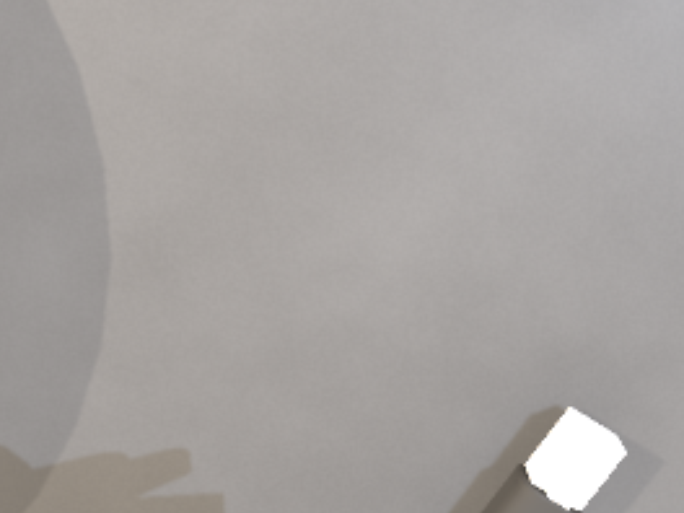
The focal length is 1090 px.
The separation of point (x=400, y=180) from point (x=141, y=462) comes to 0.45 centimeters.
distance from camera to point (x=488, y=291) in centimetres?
About 20.3 centimeters
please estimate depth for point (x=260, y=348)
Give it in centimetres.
About 20.6 centimeters
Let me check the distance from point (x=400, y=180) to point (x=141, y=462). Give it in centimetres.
That 0.45 centimeters doesn't fit this picture. I'd estimate 7.4 centimeters.
